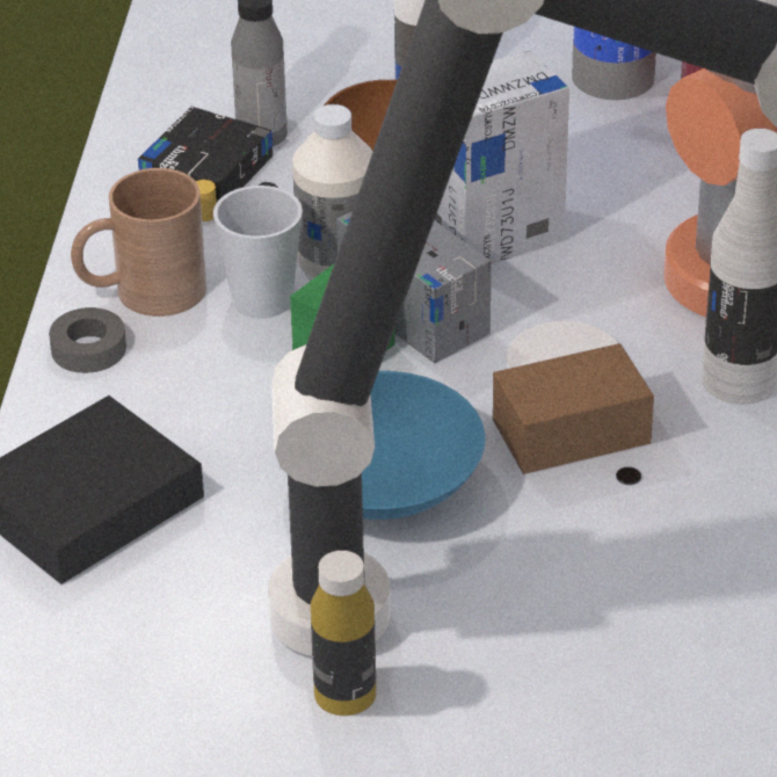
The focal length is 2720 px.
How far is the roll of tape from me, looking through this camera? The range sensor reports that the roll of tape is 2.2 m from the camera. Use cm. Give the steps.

Distance = 220.0 cm, as given
No estimate is needed, so the answer is 220.0 cm.
